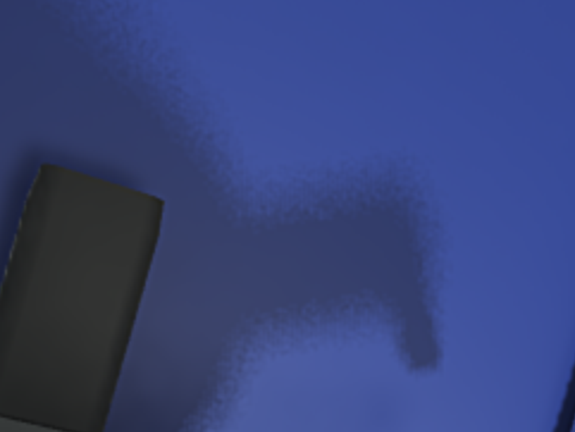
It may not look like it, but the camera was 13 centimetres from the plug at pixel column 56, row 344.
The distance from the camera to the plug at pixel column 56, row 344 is 13 centimetres.
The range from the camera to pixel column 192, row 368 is 15.4 centimetres.
